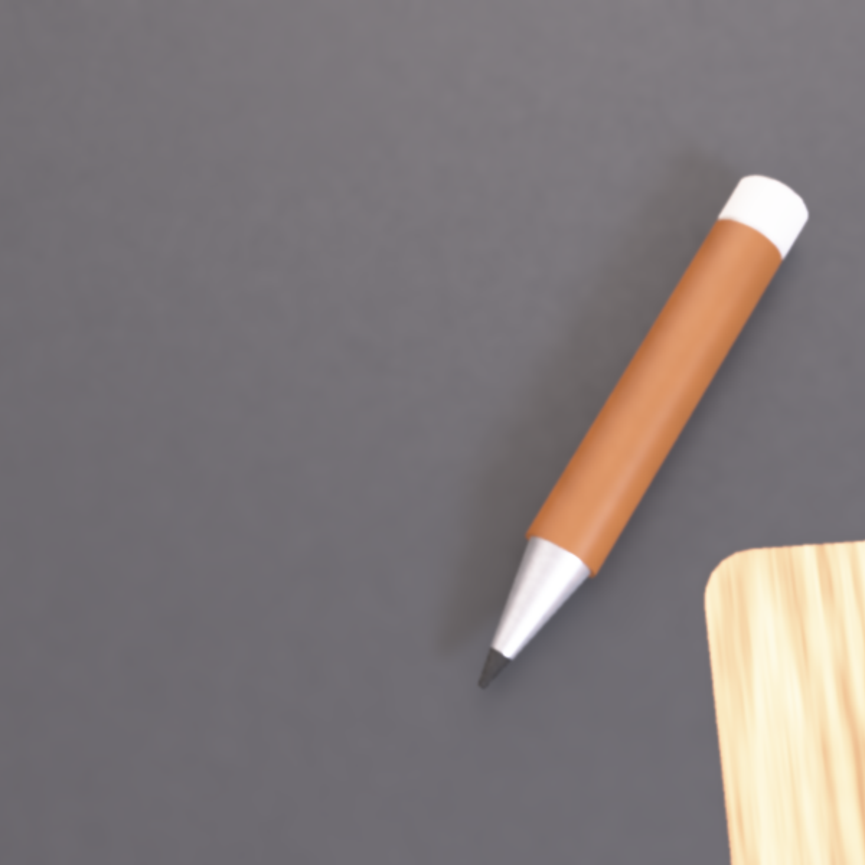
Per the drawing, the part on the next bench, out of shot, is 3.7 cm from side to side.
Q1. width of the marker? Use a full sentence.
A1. For the marker, the width is 1.7 cm.

